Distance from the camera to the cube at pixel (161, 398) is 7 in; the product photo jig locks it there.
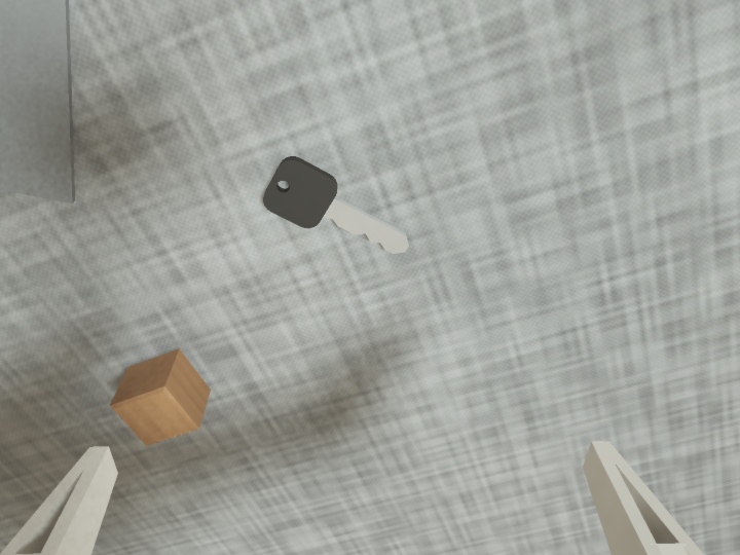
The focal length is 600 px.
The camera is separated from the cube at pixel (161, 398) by 7 in.
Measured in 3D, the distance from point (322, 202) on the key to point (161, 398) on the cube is 3 in.
